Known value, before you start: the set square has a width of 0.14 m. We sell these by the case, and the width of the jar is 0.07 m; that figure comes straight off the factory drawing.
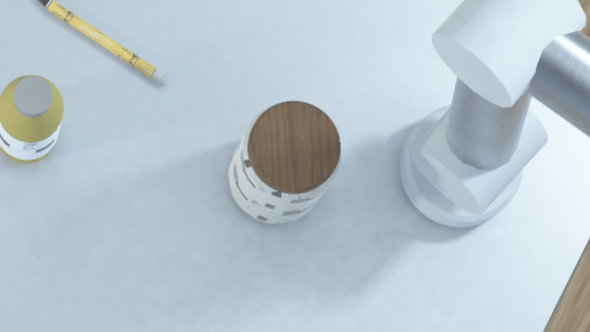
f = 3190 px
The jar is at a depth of 2.28 m.
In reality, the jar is 0.07 m wide.
